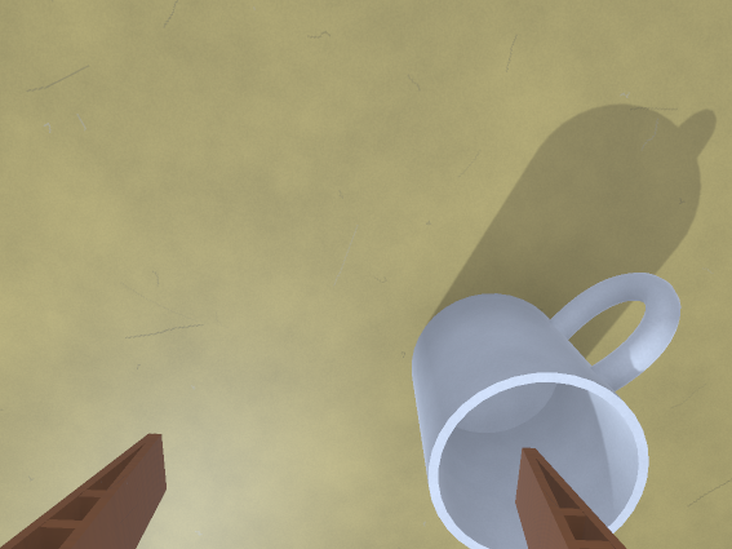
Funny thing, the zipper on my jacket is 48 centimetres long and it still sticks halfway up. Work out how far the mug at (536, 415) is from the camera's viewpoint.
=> Around 24.1 centimetres
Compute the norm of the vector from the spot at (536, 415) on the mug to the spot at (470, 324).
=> Around 6.7 centimetres
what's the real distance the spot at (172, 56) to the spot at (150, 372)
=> Around 12.9 centimetres
